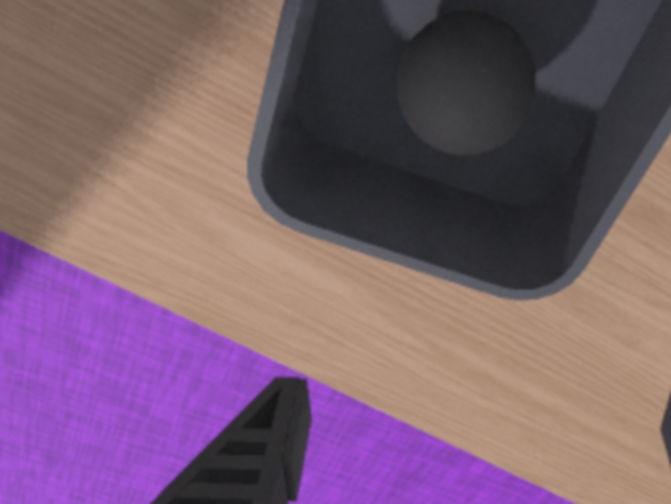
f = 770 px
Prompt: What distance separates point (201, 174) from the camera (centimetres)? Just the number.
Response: 30.5

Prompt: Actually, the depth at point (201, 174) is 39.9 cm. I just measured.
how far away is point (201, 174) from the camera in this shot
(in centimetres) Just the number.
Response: 39.9

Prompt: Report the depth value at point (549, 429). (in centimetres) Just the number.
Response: 47

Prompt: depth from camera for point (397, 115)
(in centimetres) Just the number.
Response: 35.7

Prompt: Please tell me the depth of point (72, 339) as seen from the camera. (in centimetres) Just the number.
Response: 49.2

